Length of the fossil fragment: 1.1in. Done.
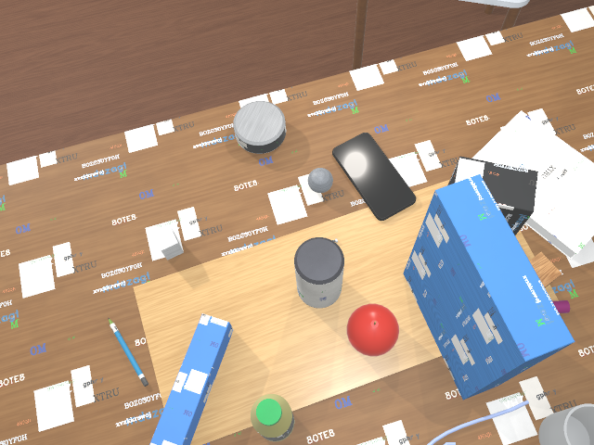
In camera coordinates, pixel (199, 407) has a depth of 32.1in.
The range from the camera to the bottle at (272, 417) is 28.3in.
